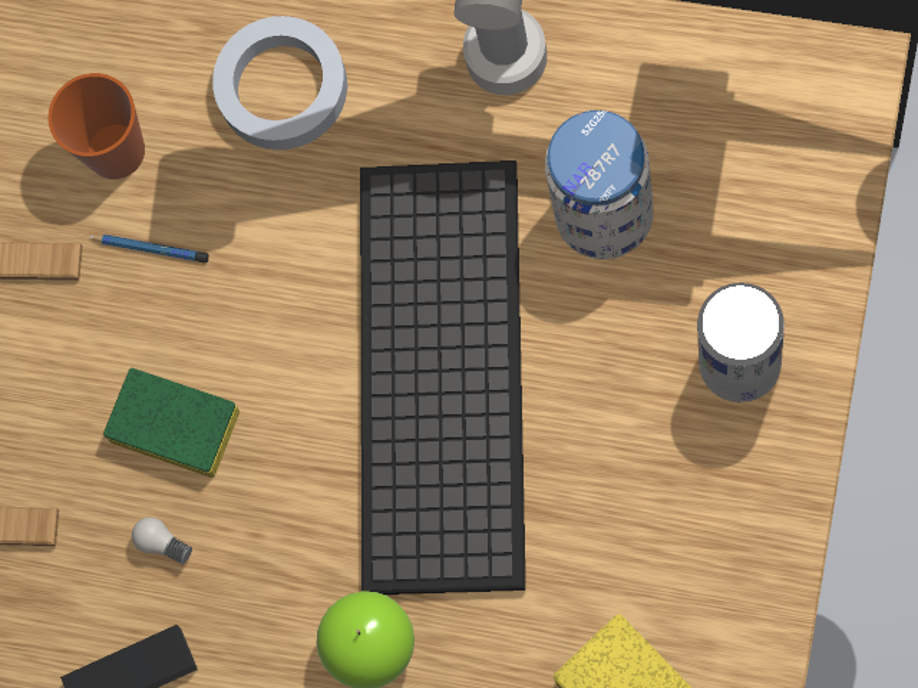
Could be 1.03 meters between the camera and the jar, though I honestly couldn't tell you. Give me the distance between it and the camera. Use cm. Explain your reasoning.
Physical span ~ 7.8 cm
Edges: (550, 189), (650, 180)
Span in pixels = sqrt((650 - 550)**2 + (189 - 180)**2) = 100 px
Focal length ~ 2630 px
Depth = focal length * physical span / span in pixels = 2630 * 7.8 / 100 = 205.1 cm
